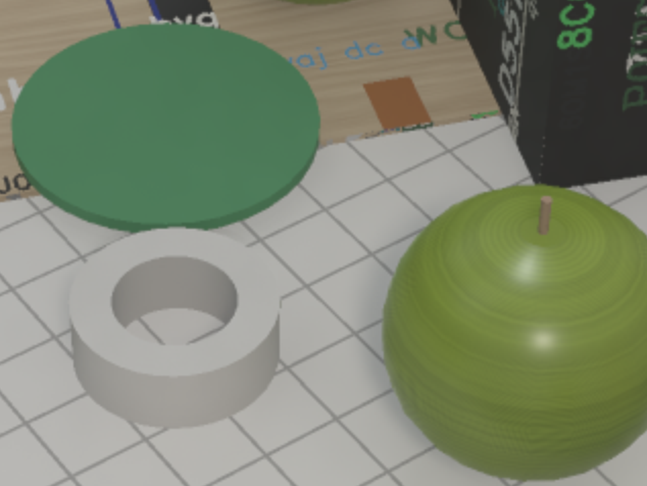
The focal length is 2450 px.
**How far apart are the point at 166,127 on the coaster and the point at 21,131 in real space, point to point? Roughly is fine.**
0.04 m

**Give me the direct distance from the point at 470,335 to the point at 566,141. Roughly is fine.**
0.12 m

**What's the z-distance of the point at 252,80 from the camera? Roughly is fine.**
0.7 m

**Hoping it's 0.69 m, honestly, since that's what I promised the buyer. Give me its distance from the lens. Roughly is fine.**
0.7 m

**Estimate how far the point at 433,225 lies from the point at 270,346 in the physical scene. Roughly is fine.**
0.06 m

